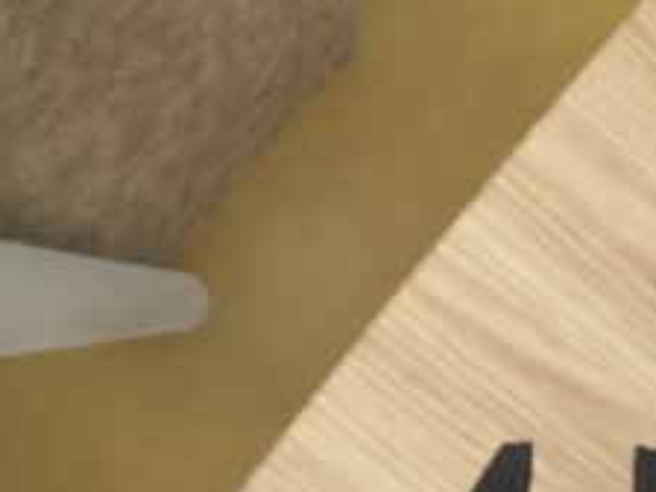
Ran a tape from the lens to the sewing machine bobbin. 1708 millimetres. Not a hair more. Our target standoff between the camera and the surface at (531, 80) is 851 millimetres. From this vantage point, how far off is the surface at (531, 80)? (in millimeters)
1115 millimetres

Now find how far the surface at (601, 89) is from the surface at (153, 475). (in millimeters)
1031 millimetres

